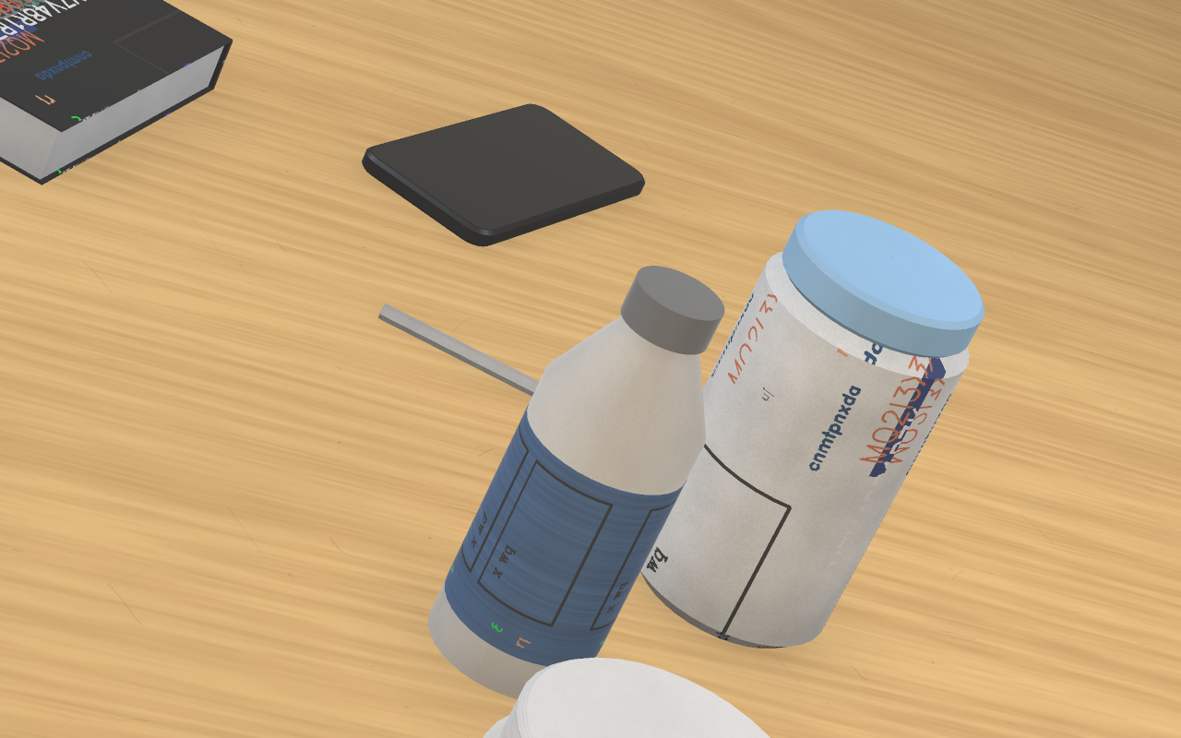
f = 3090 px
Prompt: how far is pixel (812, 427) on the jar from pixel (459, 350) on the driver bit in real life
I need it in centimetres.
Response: Roughly 19cm

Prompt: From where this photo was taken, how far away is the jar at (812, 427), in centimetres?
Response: Roughly 104cm

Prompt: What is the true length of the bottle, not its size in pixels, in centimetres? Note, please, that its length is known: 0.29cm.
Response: 0.29cm can't be right. It looks like about 15cm.

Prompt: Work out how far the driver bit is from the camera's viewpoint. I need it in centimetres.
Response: Roughly 118cm

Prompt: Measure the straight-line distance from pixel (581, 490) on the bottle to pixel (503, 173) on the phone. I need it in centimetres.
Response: Roughly 38cm

